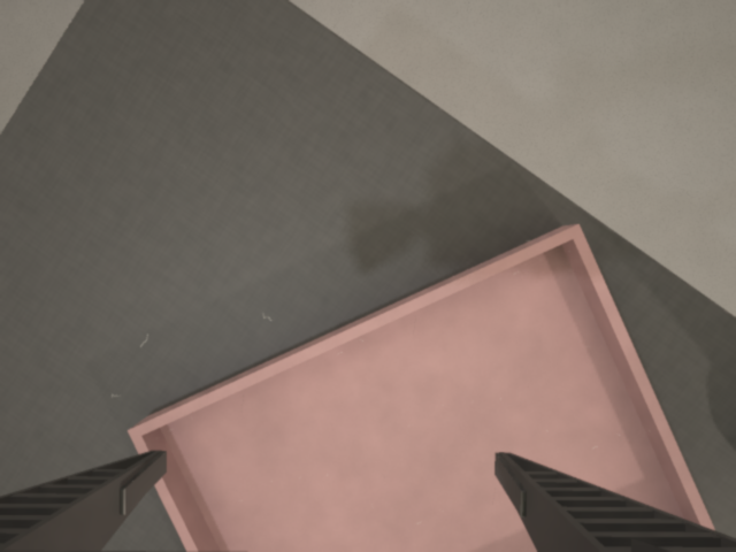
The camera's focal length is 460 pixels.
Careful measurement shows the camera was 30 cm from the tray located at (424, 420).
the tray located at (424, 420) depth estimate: 30 cm
